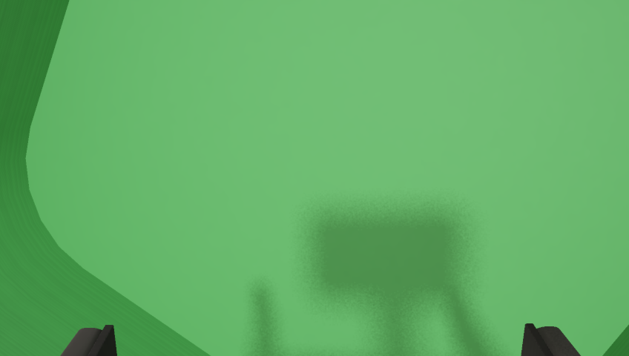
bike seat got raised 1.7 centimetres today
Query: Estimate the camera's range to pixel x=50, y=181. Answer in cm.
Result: 29.6
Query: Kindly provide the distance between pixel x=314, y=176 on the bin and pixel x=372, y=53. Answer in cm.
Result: 5.5
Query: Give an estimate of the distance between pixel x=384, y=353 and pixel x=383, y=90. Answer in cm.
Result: 11.2
